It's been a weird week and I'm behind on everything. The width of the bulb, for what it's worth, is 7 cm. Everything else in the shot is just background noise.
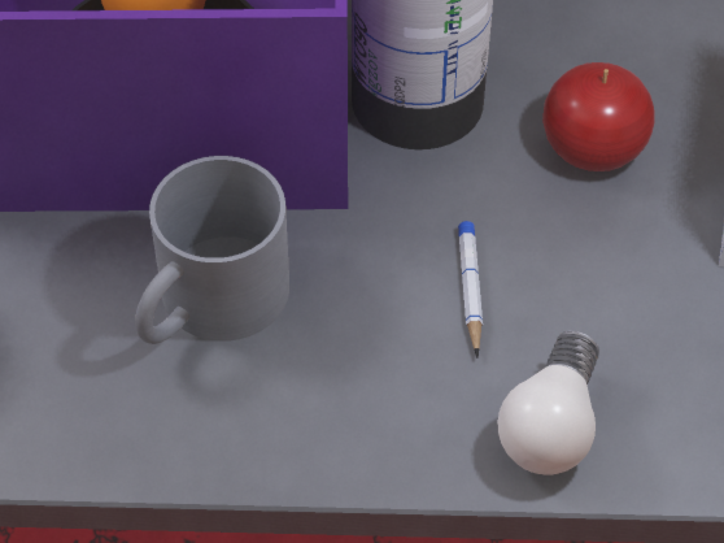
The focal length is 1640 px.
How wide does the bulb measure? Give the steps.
True span ~ 7.0 cm (from the question)
Answer: 7.0 cm
